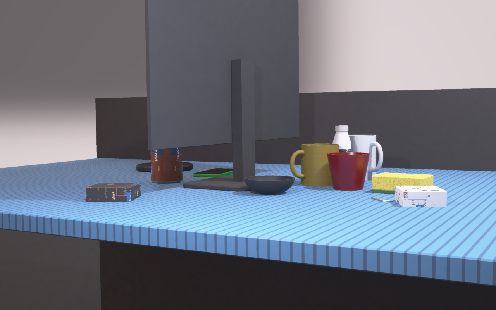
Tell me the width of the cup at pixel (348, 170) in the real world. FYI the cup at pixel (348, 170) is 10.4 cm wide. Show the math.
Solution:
True span ≈ 10.4 cm (given)
No estimate is needed, so the answer is 10.4 cm.
